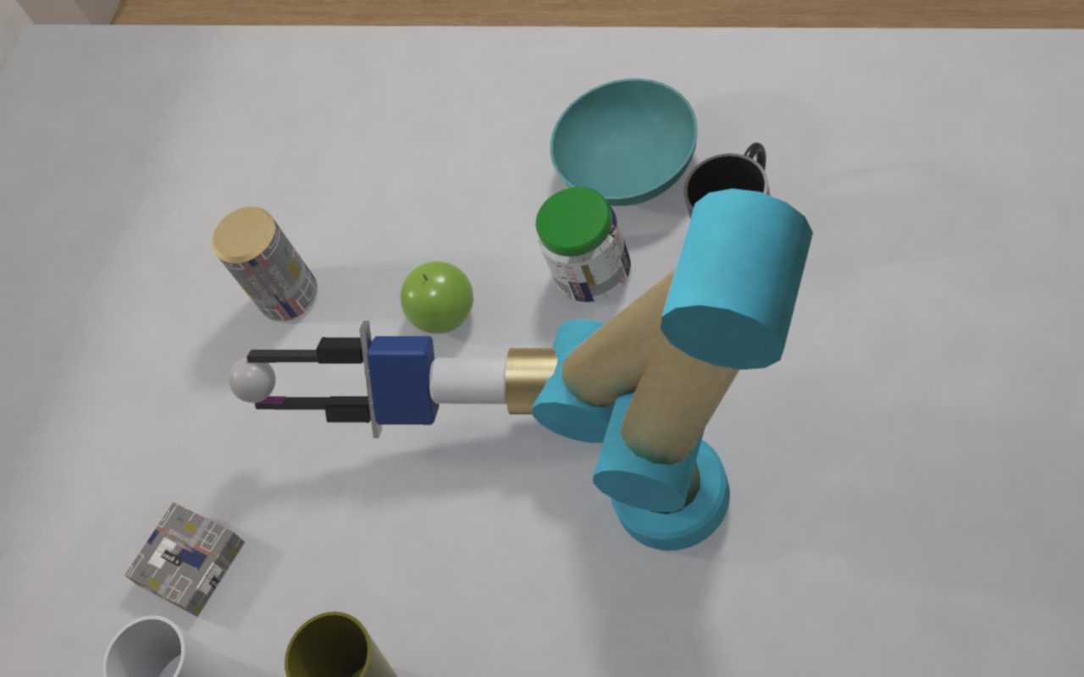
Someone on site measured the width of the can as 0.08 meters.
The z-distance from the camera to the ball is 1.59 meters.
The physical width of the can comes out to 0.08 meters.
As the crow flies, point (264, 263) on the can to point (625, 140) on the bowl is 0.48 meters.
